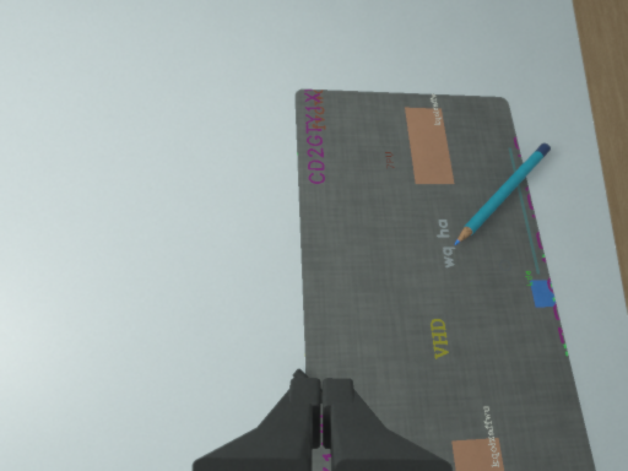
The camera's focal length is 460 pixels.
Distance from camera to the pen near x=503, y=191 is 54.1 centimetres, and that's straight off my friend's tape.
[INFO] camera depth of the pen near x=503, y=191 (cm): 54.1
